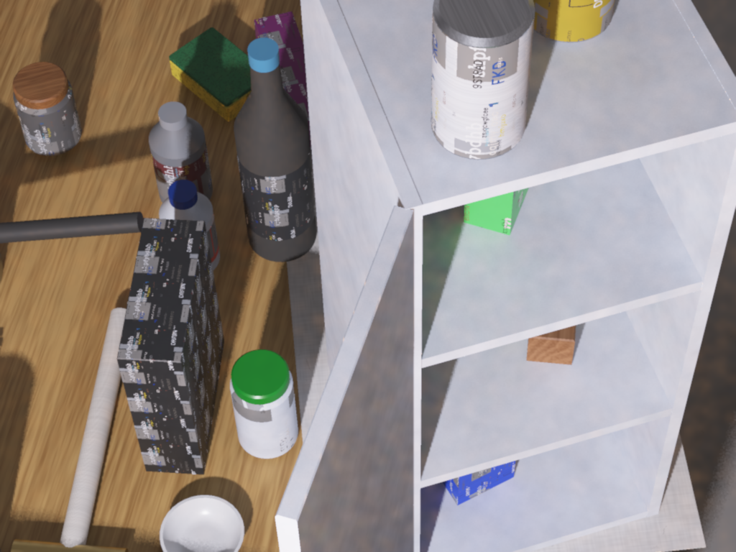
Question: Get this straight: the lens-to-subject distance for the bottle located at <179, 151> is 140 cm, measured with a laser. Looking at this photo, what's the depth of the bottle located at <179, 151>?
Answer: 140 cm

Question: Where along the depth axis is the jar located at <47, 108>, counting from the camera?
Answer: 145 cm

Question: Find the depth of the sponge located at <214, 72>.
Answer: 152 cm

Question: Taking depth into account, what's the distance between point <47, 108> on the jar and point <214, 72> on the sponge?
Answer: 15 cm

